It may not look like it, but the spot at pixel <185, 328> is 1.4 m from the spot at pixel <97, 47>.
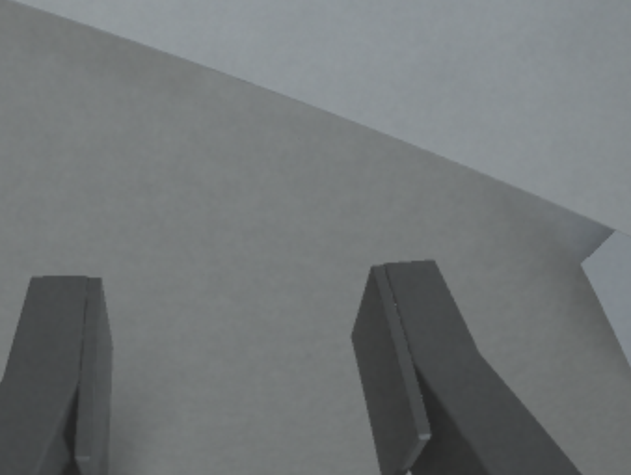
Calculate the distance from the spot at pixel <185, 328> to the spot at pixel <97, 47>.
1.4 m.

